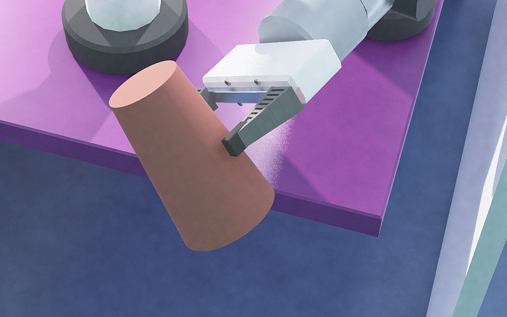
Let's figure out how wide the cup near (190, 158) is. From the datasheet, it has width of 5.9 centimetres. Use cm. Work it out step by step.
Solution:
Actual size = 5.9 cm (your figure)
So the width is 5.9 cm.
